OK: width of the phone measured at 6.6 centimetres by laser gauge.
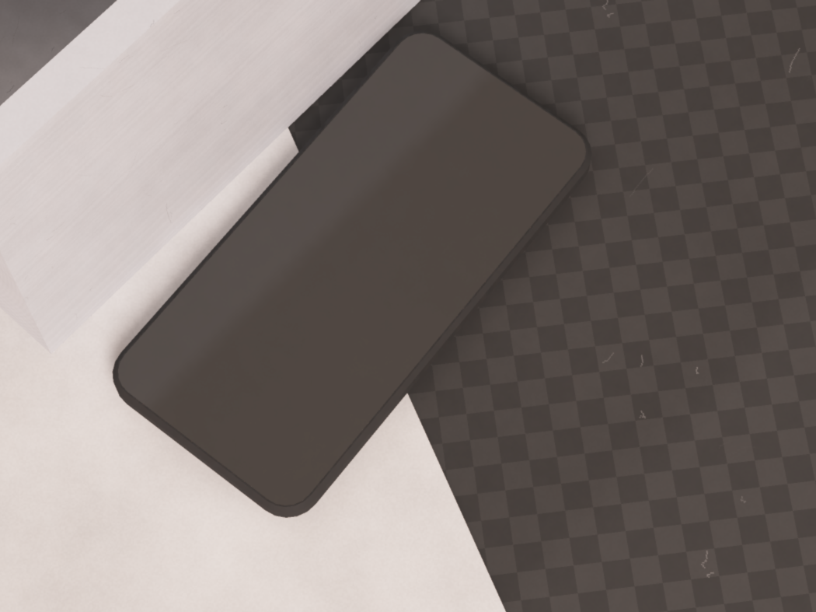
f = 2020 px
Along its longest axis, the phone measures 13.6 centimetres.
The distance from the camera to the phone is 54.2 centimetres.
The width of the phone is 6.6 centimetres.
